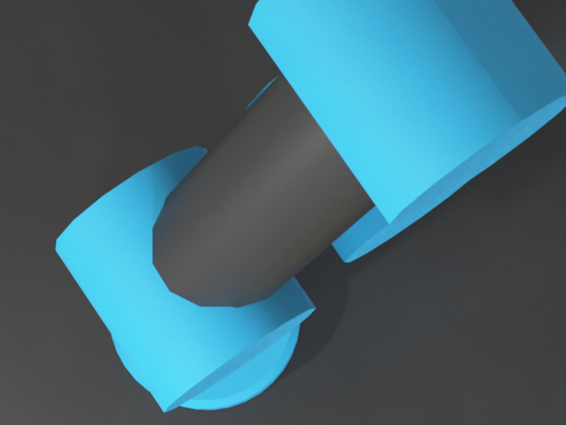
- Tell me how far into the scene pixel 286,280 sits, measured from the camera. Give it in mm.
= 561
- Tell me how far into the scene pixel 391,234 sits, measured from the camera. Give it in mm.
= 684
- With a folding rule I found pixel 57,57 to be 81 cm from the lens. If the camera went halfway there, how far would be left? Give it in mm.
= 405
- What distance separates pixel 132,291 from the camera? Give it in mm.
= 578
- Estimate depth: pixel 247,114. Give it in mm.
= 527
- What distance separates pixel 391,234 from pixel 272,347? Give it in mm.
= 103
